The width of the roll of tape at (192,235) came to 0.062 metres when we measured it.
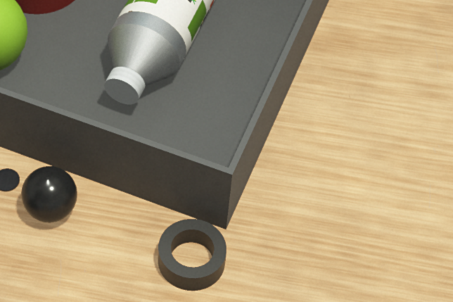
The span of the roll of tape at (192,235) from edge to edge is 0.062 metres.
